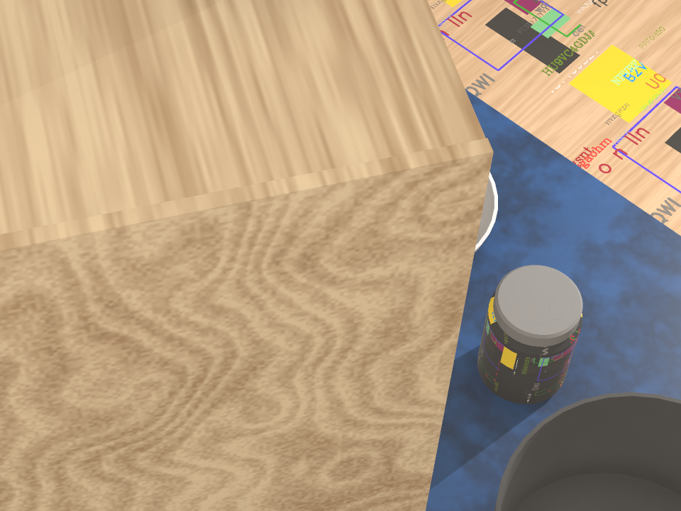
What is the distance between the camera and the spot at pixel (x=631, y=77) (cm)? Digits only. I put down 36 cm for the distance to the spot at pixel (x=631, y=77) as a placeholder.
226.4

